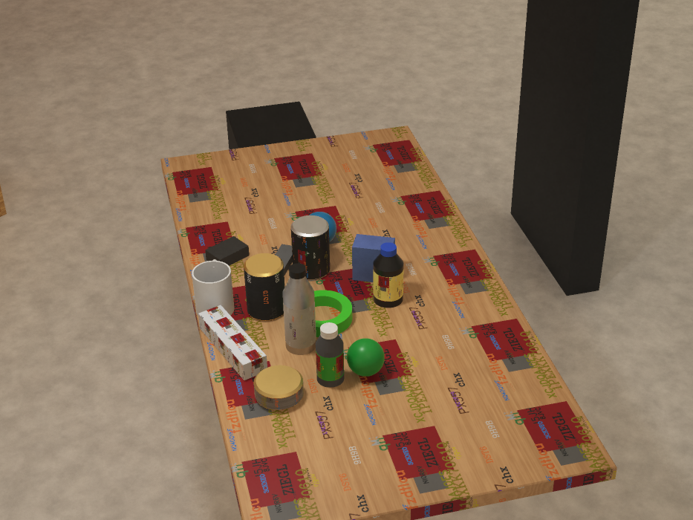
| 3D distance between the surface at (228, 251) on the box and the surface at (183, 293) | 118 cm |
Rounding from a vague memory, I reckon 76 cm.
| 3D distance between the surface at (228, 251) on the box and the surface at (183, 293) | 118 cm |
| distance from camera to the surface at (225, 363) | 205 cm |
